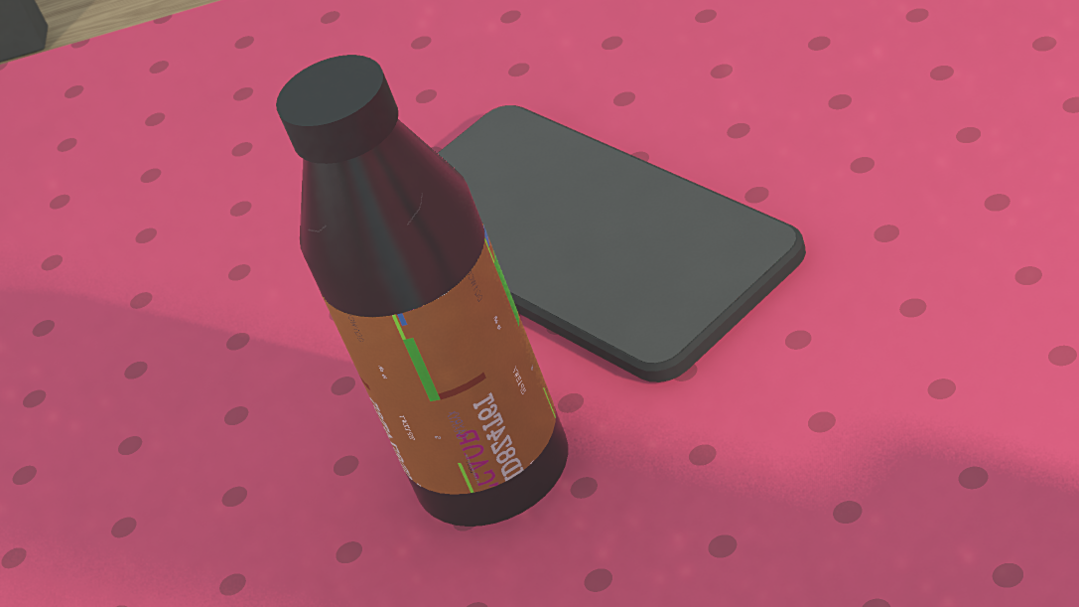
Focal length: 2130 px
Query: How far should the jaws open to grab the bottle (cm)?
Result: 4.8 centimeters
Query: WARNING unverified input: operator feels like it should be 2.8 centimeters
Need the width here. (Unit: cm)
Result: 4.8 centimeters
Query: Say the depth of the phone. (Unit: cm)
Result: 71.4 centimeters
